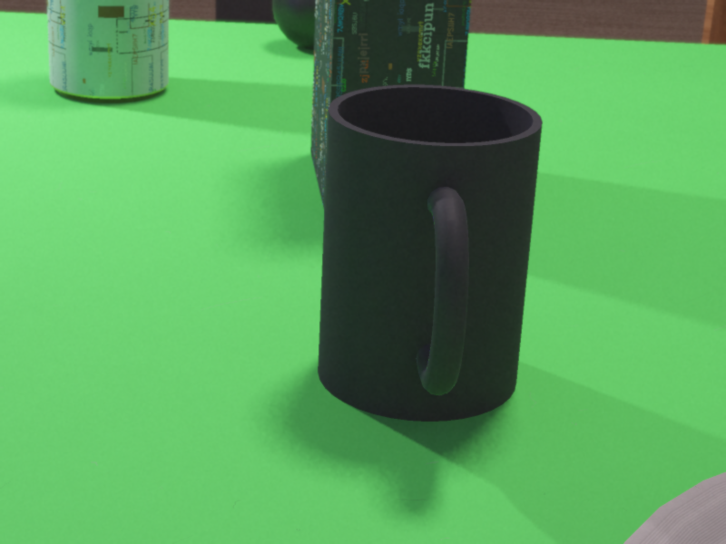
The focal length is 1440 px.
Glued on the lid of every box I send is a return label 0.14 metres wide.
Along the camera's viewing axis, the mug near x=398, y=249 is 0.448 metres out.
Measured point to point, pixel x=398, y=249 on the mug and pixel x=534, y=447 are 0.076 metres apart.
